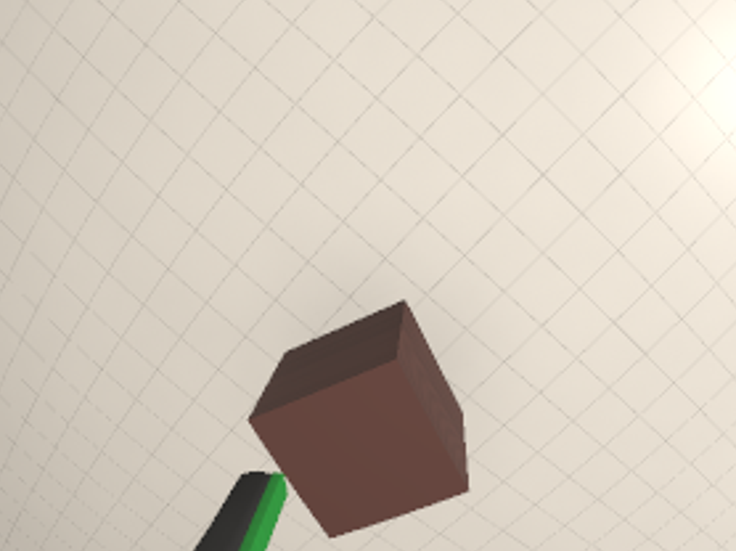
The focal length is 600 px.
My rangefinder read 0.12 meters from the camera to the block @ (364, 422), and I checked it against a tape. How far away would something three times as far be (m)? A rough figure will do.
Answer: 0.36 meters
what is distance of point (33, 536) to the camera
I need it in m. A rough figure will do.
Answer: 0.19 meters
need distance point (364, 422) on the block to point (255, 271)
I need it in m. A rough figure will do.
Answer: 0.05 meters
